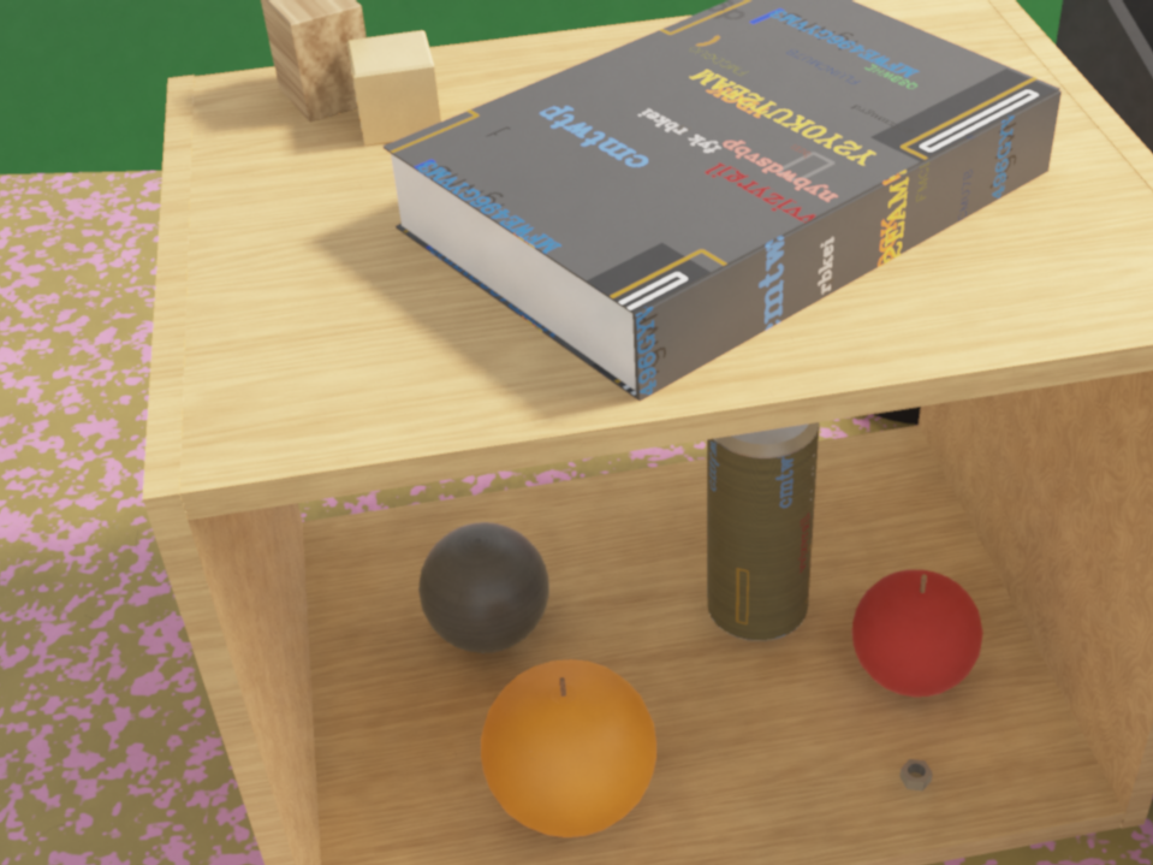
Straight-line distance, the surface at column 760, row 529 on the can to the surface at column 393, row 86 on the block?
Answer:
Approx. 26.9 cm
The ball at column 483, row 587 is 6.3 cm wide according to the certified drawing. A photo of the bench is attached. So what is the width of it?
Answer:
6.3 cm
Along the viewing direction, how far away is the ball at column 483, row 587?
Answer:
Approx. 73.8 cm
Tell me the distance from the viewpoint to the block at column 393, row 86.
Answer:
Approx. 61.2 cm
